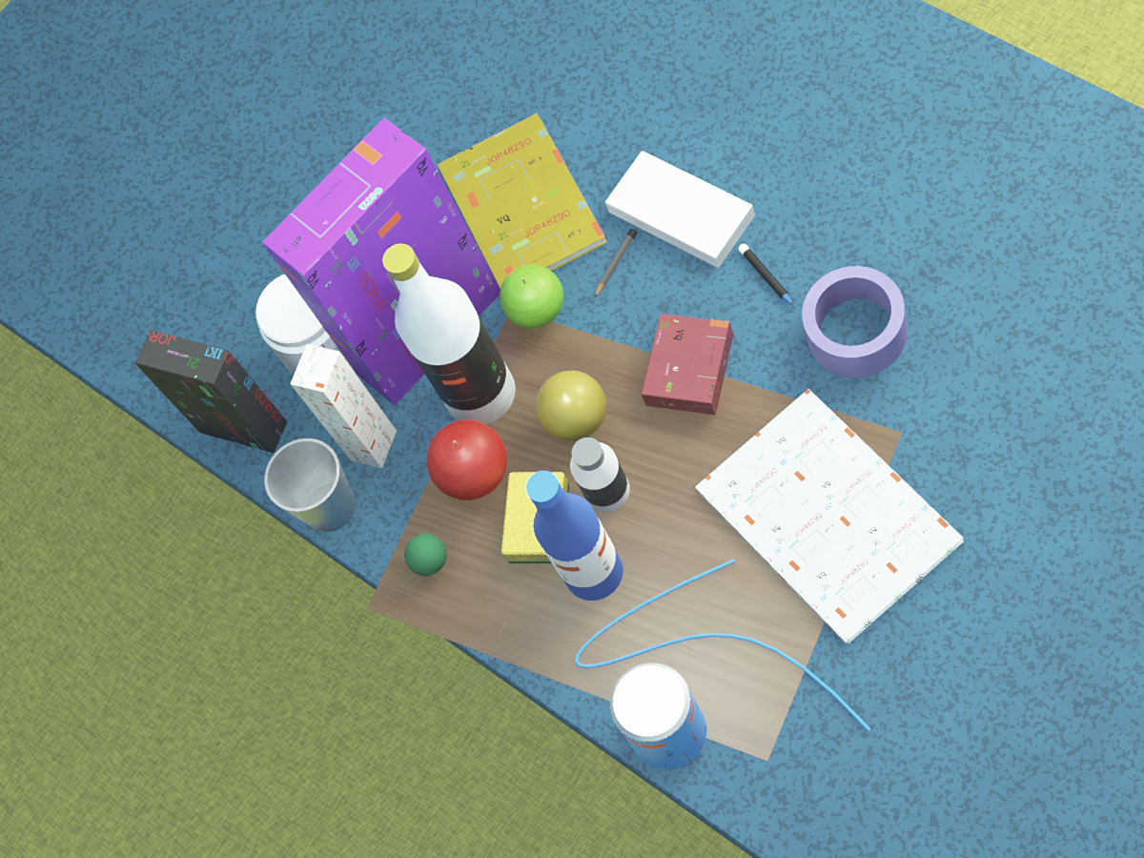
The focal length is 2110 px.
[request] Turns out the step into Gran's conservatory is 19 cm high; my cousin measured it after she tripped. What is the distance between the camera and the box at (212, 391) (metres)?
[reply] About 2.09 m
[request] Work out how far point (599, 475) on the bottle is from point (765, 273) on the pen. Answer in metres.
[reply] About 0.3 m
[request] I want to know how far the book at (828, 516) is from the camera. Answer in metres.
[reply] About 2.06 m
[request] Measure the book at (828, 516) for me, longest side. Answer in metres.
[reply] About 0.22 m
